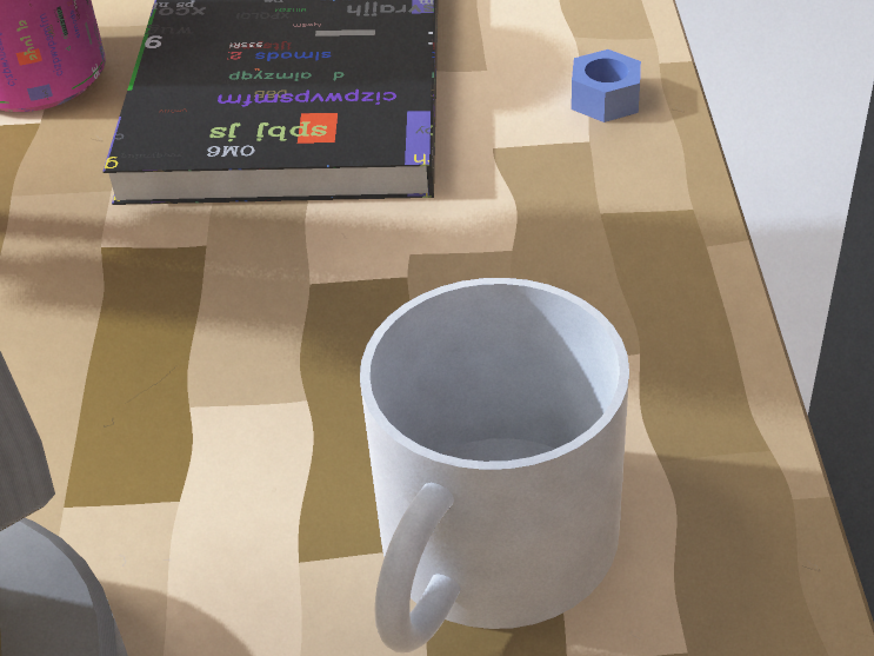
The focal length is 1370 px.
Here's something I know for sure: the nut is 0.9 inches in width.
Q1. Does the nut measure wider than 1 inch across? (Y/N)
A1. N

